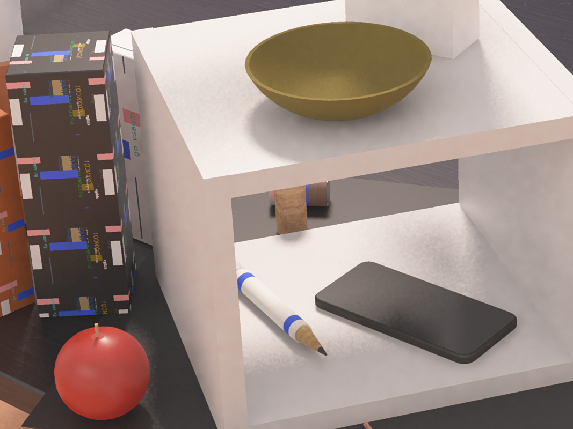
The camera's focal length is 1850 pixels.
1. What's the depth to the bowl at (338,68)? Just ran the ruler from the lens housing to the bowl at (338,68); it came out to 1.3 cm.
That 1.3 cm doesn't fit this picture. I'd estimate 1.3 meters.
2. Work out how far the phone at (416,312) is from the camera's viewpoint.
Estimated at 1.38 meters.
